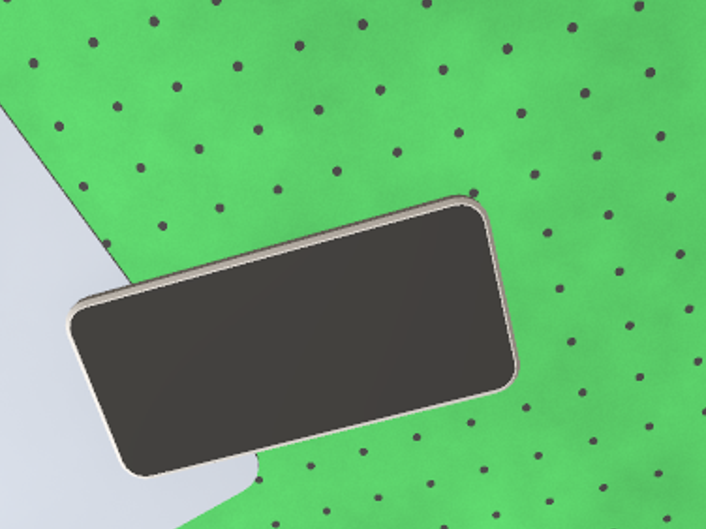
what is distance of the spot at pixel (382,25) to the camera 25 centimetres
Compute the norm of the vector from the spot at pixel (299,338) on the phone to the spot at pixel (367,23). 10 centimetres
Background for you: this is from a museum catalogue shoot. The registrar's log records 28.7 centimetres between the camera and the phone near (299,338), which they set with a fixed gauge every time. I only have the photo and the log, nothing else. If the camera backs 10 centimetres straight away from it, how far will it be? 38.7 centimetres
